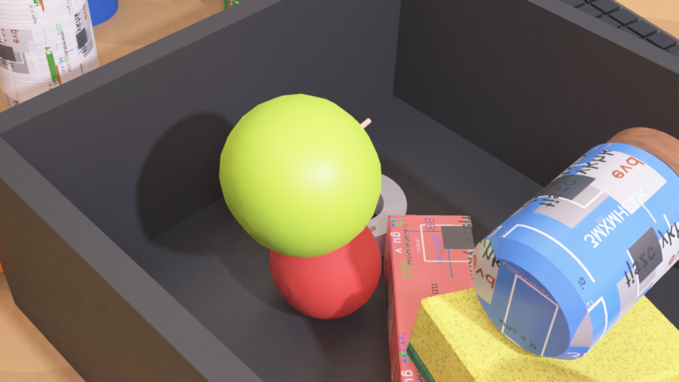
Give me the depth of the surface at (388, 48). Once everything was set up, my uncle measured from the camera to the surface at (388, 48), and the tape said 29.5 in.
It's 29.5 in away.
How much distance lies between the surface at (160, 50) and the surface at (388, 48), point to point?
It comes to 9.5 in.
